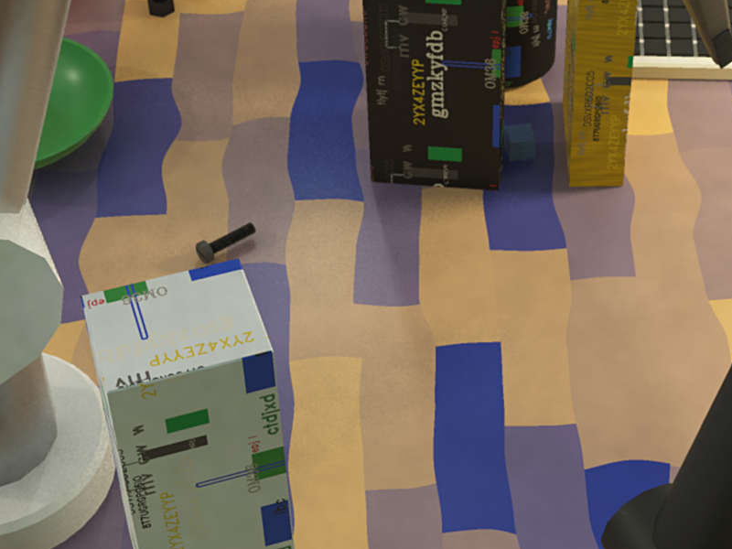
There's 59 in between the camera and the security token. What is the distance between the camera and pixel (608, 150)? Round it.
47 in, roughly.

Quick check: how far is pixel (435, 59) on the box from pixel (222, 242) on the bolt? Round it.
Just about 7 in.

